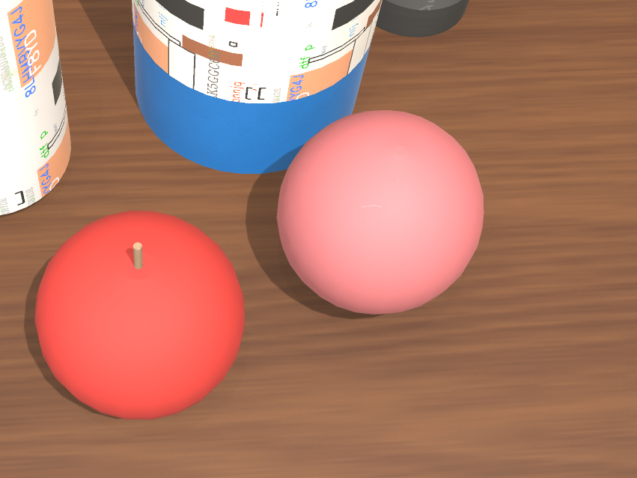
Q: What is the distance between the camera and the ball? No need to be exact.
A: around 29 cm
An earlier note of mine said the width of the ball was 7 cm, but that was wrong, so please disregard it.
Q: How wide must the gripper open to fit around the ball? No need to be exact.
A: around 6 cm
